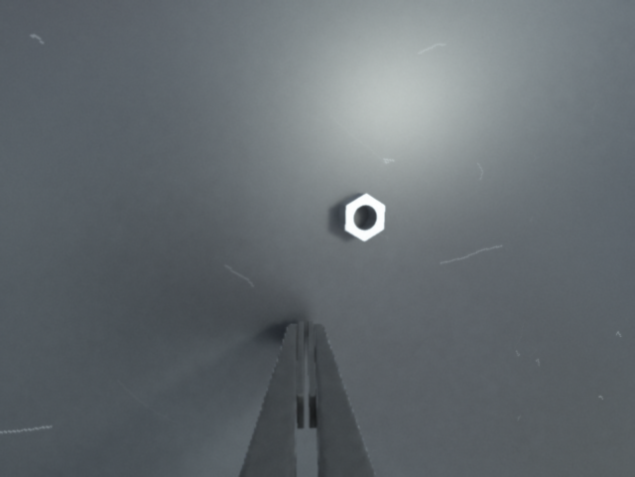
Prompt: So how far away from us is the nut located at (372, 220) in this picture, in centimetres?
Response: approximately 10.7 cm

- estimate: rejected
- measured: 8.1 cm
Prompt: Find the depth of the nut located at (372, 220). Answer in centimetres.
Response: 8.1 cm

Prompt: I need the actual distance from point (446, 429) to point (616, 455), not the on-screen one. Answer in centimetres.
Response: approximately 5.4 cm

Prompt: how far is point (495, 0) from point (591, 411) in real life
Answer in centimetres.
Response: approximately 9.7 cm

